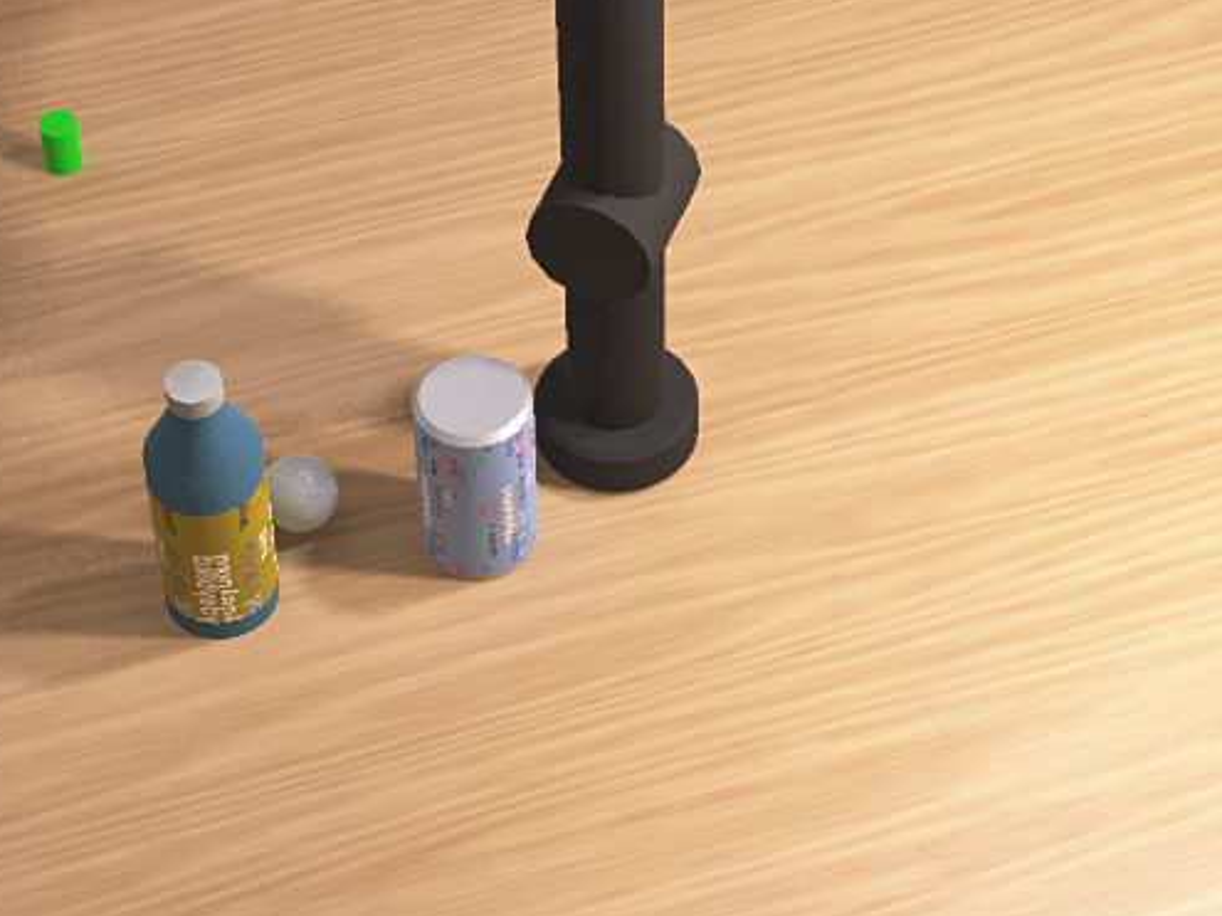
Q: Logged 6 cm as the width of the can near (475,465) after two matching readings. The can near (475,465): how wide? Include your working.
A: True size ≈ 6.0 cm (your figure)
There's nothing to calculate: the width is 6.0 cm.
